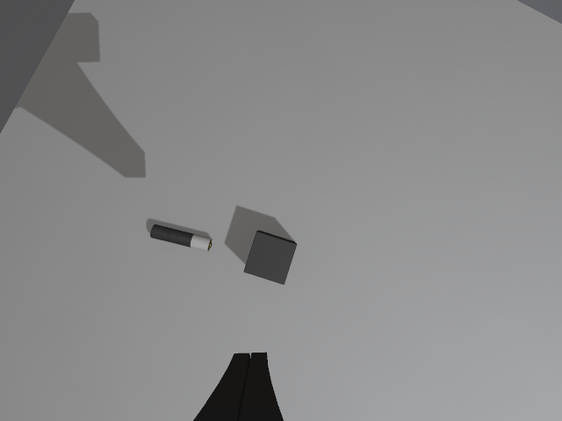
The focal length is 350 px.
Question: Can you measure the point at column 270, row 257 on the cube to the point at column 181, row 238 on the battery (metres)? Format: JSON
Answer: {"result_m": 0.07}

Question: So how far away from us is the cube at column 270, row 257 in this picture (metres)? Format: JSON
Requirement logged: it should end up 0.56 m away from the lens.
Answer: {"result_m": 0.239}

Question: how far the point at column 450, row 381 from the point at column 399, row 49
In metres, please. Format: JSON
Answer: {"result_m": 0.26}

